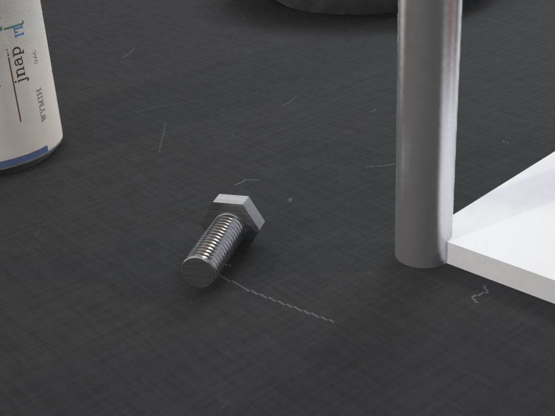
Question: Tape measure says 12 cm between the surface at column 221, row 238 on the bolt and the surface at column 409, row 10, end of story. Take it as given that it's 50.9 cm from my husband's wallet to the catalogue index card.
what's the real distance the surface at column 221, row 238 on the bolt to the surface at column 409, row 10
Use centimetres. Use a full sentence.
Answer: The Euclidean distance from the surface at column 221, row 238 on the bolt to the surface at column 409, row 10 measures 12 cm.

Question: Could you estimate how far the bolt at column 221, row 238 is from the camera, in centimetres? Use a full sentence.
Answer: The bolt at column 221, row 238 sits 36.5 cm from the camera.

